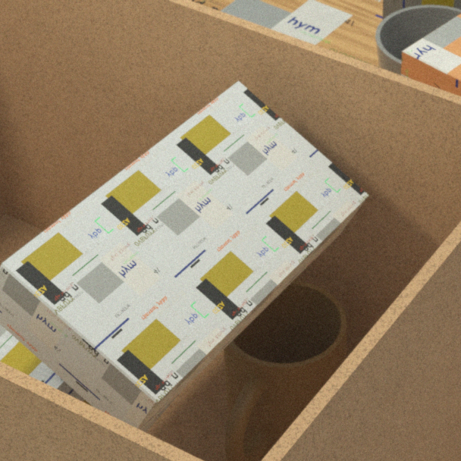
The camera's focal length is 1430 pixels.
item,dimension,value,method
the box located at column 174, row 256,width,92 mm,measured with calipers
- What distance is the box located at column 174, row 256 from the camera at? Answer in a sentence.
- Relative to the camera, the box located at column 174, row 256 sits at a depth of 652 mm.
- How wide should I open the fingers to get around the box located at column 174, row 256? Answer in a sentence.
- The box located at column 174, row 256 has a width of 92 mm.
